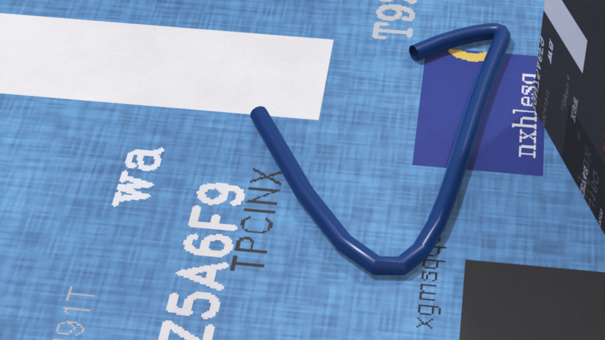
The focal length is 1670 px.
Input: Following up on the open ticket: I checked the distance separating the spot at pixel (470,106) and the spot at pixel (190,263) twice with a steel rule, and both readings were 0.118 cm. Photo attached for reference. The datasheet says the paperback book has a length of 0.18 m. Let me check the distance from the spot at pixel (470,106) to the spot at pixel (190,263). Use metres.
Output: I think there's been a mix-up: it looks like 0.118 m, not 0.118 cm.
